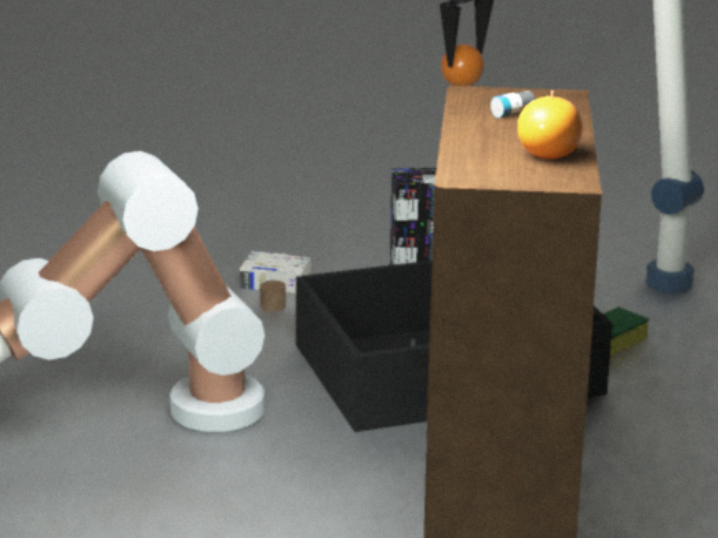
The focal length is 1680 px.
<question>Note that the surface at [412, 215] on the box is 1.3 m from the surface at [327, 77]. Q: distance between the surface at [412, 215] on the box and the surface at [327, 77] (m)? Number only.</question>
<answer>1.3</answer>
